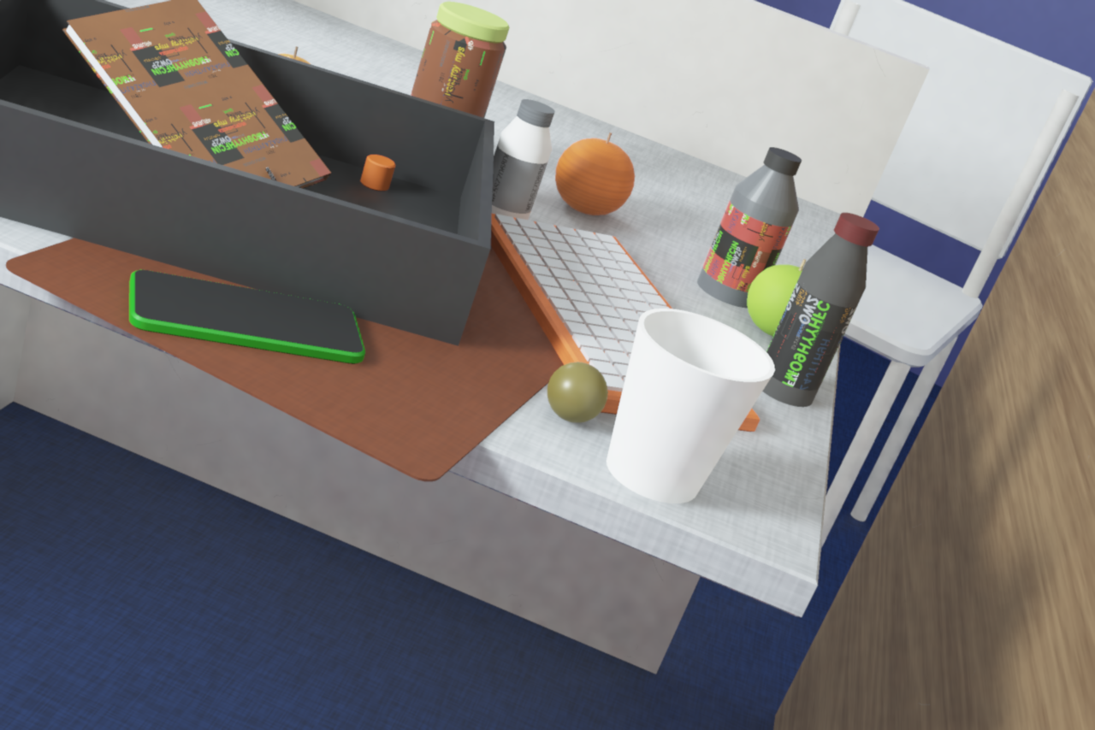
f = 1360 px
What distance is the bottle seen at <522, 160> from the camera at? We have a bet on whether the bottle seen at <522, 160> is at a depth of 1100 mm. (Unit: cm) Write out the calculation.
Actual span ≈ 10.0 cm
Edge pixels: (502, 214), (539, 102)
Span in pixels = √((539 − 502)² + (214 − 102)²) = 118 px
Distance from the camera = focal length × actual span ÷ span in pixels = 1360 × 10.0 ÷ 118 = 115.3 cm
